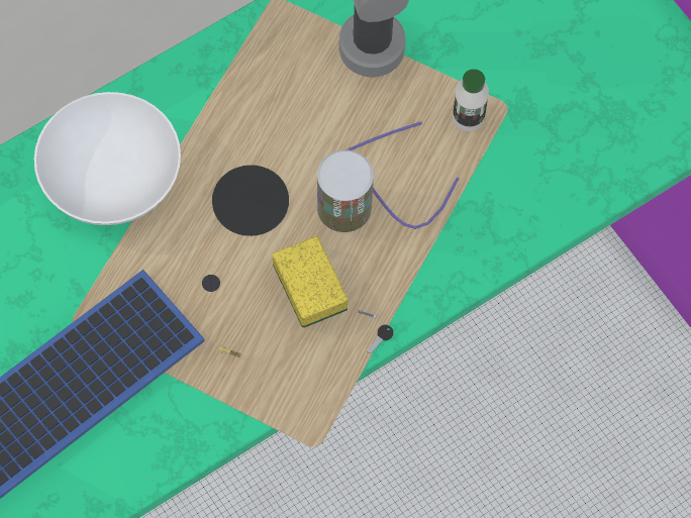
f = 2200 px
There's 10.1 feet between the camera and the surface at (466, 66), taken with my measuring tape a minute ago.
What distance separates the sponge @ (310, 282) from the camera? Around 9.5 feet.
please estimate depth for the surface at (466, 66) 10.1 feet.
